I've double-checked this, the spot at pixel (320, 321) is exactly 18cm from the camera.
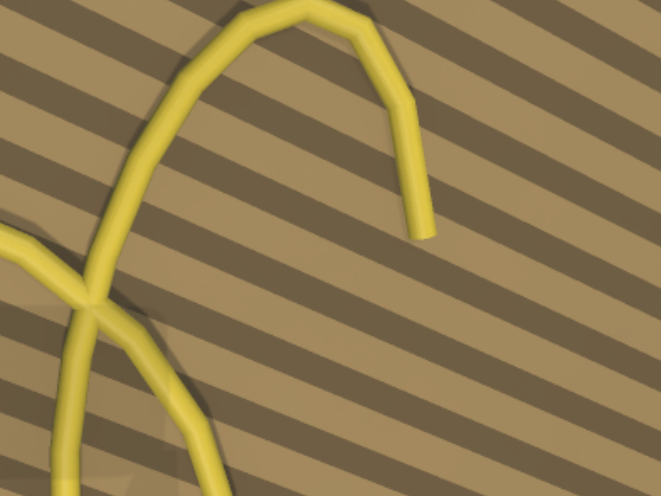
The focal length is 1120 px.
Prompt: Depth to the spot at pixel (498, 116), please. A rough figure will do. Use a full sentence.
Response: The camera sees the spot at pixel (498, 116) at a depth of 18cm.

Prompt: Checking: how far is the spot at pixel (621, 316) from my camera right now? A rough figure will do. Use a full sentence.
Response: In camera coordinates, the spot at pixel (621, 316) has a depth of 20cm.

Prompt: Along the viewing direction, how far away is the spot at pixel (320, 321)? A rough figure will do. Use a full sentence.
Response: Relative to the camera, the spot at pixel (320, 321) sits at a depth of 18cm.

